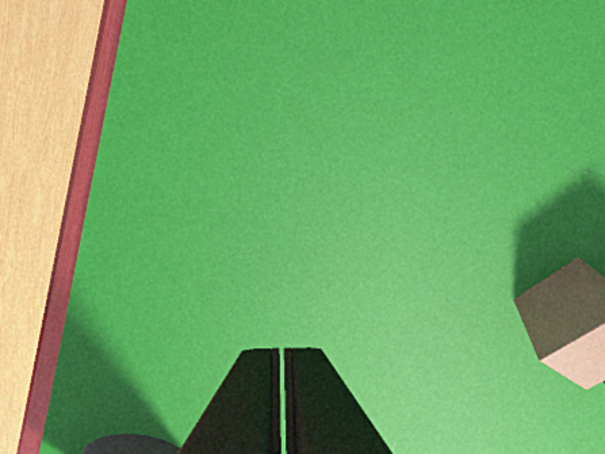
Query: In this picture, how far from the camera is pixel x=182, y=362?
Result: 26.8 centimeters
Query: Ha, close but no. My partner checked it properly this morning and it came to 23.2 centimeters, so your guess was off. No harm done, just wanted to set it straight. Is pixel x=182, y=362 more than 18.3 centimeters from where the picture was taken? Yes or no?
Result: yes
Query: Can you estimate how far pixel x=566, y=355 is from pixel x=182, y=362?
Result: 14.6 centimeters
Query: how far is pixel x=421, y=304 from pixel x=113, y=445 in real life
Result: 16.2 centimeters
